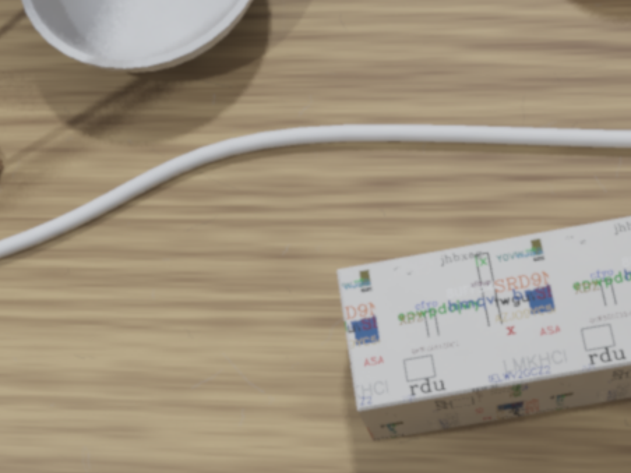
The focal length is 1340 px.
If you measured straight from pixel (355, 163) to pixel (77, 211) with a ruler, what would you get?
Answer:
9.9 cm
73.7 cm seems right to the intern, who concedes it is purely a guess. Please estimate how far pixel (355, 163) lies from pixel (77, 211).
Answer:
9.9 cm
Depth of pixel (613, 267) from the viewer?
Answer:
39.7 cm
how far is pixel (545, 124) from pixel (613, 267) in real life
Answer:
8.1 cm
